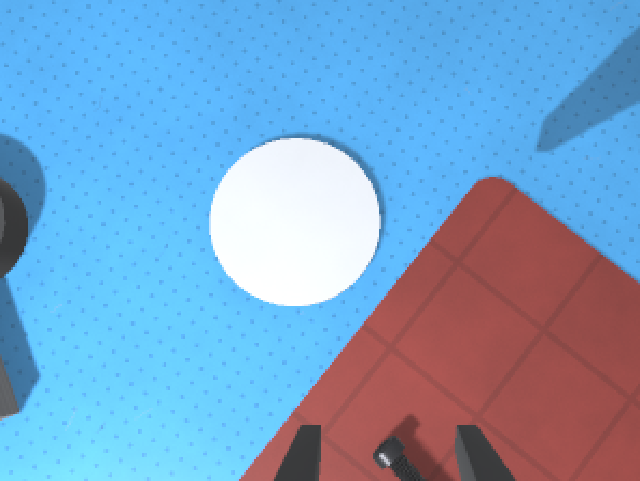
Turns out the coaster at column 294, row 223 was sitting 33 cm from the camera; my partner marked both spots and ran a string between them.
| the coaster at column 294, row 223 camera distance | 33 cm |
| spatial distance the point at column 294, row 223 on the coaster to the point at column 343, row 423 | 11.8 cm |
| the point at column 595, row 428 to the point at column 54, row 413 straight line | 30.8 cm |
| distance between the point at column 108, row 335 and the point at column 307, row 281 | 11.8 cm |
